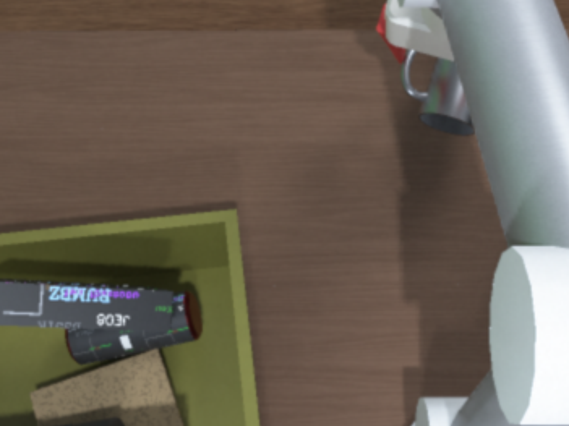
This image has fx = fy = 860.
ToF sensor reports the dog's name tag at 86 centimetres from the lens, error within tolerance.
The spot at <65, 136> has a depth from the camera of 106.3 centimetres.
